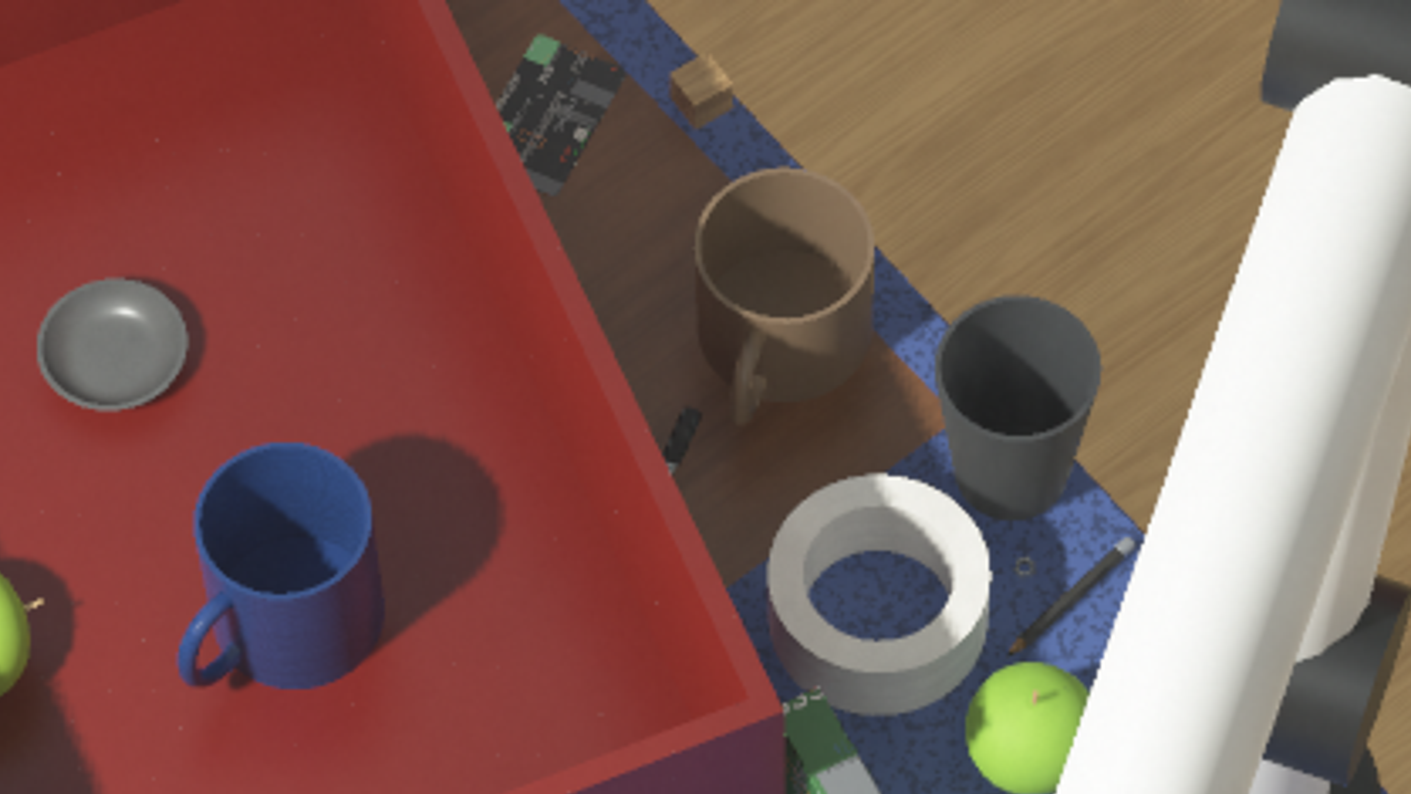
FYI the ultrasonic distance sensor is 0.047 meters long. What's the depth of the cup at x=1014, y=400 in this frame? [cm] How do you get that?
Actual span ≈ 11.5 cm
Edges: (1017, 295), (1017, 518)
Apparent span = 518 - 295 = 223 px
Focal length ≈ 5970 px
Depth = focal length × actual span / apparent span = 5970 × 11.5 / 223 = 307.9 cm
